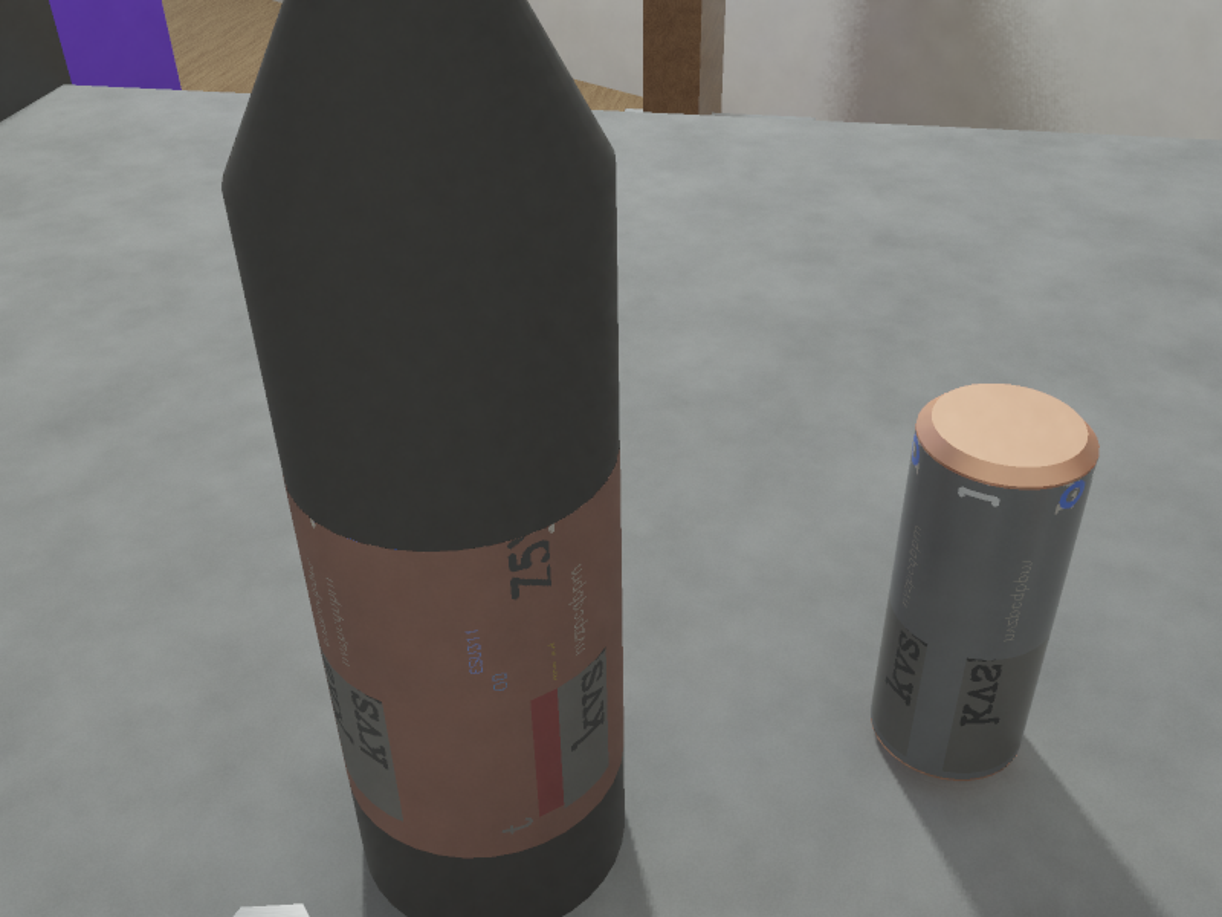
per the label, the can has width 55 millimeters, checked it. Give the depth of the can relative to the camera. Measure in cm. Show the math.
Actual size ≈ 5.5 cm, as given
Edges: (894, 561), (1057, 601)
Apparent size = √((1057 - 894)² + (601 - 561)²) = 168 px
Focal length ≈ 1200 px
Depth = focal length × actual size / apparent size = 1200 × 5.5 / 168 = 39.3 cm
